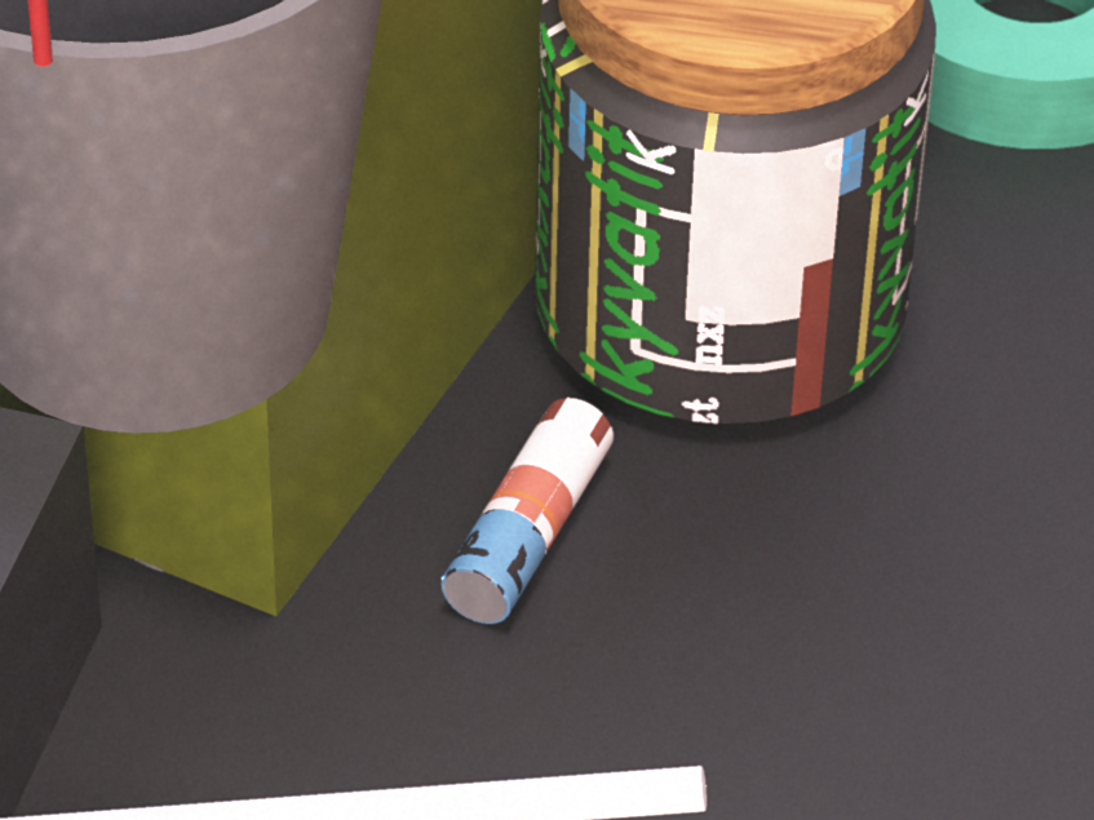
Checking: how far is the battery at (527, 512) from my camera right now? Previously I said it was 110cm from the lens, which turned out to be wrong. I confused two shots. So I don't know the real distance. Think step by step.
Physical size: about 1.4 cm
Edges: (497, 492), (558, 529)
Size in pixels = sqrt((558 - 497)^2 + (529 - 492)^2) = 71 px
Focal length: about 4130 px
Distance from the camera = focal length * physical size / size in pixels = 4130 * 1.4 / 71 = 81.4 cm
